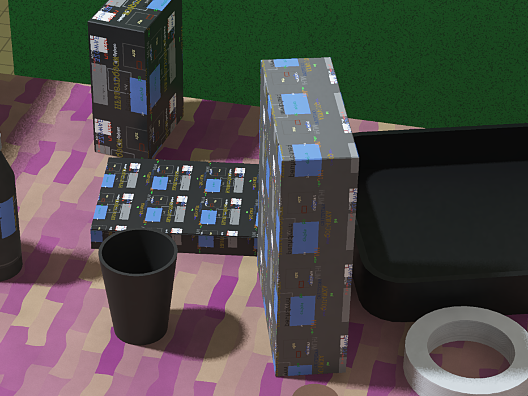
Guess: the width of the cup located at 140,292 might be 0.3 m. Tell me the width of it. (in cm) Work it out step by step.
Distance ≈ 129.1 cm
Endpoints: (106, 292), (173, 279)
Span in pixels = √((173 - 106)² + (292 - 279)²) = 68 px
Focal length ≈ 1490 px
Real span = distance · span in pixels / focal length = 129.1 · 68 / 1490 = 5.9 cm
